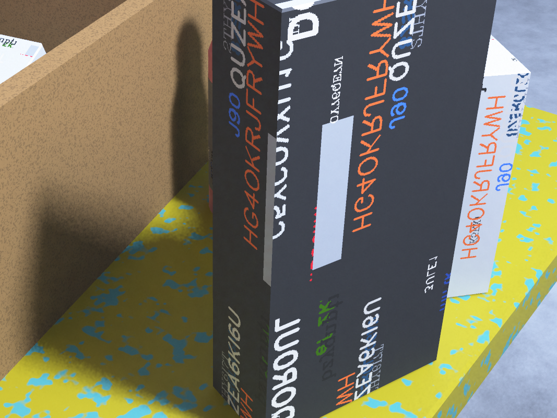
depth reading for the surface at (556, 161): 59 centimeters
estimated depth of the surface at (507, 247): 51 centimeters
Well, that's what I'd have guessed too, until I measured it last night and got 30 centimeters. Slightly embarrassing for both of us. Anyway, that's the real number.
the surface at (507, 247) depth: 30 centimeters
